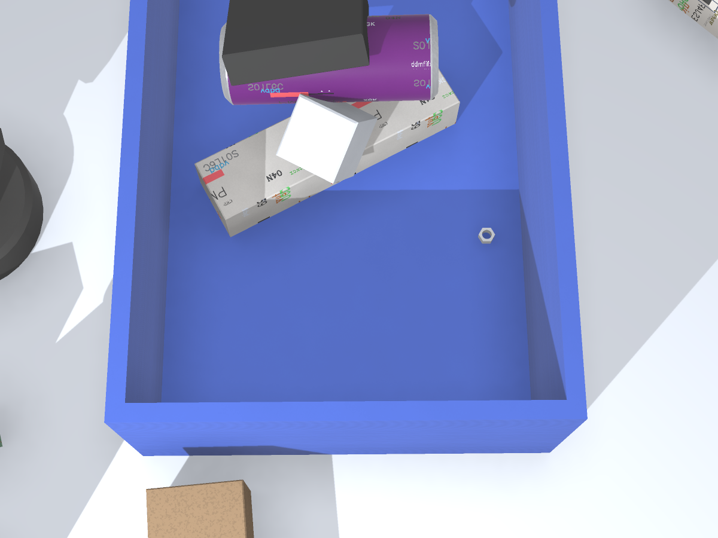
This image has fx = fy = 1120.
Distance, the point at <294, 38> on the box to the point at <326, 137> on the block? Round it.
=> 6 centimetres
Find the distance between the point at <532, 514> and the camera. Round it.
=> 71 centimetres
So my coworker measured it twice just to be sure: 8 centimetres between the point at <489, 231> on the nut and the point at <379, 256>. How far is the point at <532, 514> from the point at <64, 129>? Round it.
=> 43 centimetres
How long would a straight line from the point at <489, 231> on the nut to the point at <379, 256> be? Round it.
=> 8 centimetres
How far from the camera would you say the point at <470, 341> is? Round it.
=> 77 centimetres
